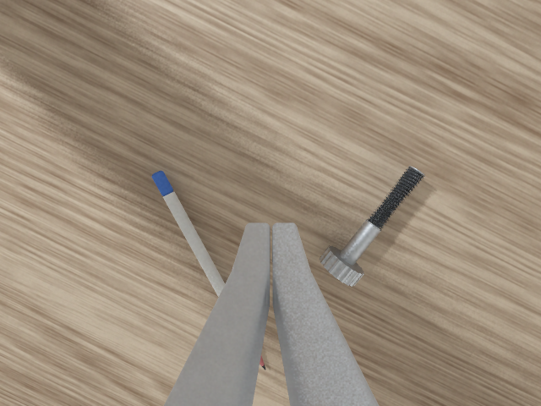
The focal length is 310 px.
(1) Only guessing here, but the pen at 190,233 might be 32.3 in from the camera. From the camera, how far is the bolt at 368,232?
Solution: 6.4 in.
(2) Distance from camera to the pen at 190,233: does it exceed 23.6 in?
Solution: No.
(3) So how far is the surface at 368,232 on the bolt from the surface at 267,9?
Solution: 5 in.
